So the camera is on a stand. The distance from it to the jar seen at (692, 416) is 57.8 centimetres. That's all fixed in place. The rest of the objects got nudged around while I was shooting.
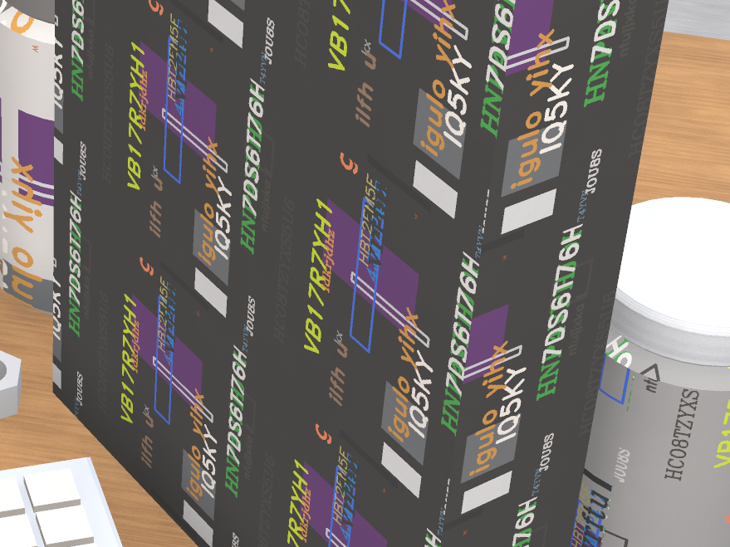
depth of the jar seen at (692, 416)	57.8 centimetres
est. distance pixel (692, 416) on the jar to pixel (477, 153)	11.6 centimetres
